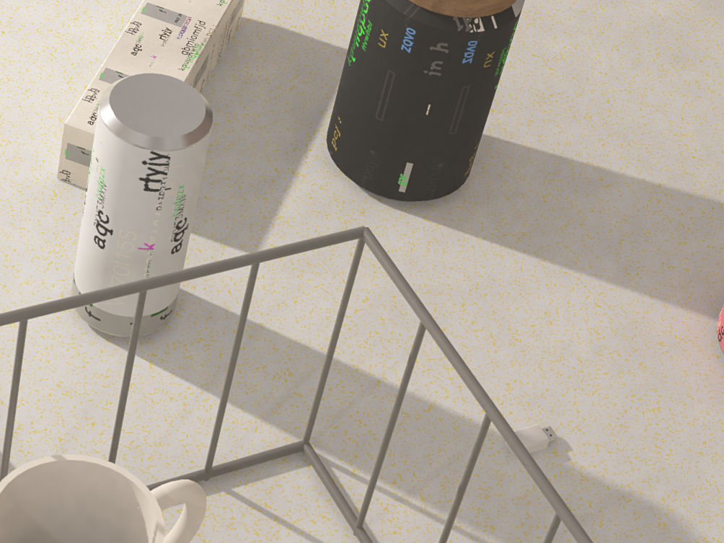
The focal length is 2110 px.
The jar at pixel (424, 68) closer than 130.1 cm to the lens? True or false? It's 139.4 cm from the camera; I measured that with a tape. False.
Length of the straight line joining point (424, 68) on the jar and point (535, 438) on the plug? It comes to 25.5 cm.
